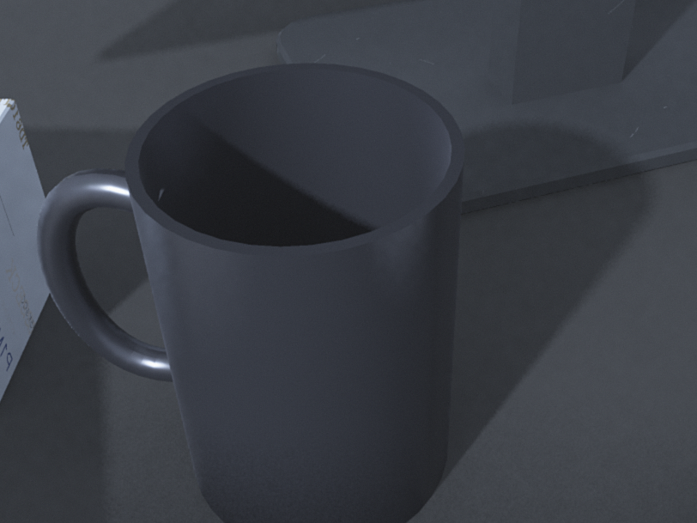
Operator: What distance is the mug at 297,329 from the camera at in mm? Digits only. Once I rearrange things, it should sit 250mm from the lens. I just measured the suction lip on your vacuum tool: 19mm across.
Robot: 201
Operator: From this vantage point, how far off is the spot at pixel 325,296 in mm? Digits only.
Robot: 195
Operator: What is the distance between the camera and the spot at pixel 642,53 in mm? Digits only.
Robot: 441
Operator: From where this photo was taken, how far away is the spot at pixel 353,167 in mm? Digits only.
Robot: 261
